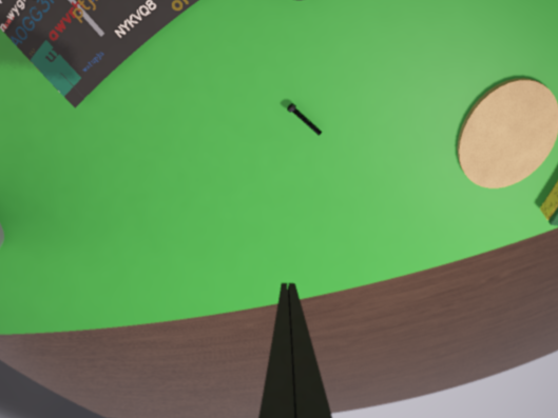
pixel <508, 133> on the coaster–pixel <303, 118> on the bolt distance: 0.16 m
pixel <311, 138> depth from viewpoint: 0.233 m
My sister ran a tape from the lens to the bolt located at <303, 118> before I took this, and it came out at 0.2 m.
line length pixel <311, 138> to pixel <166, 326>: 2.095 m
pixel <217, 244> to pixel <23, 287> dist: 0.268 m
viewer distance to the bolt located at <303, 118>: 0.2 m
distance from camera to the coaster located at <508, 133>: 0.205 m
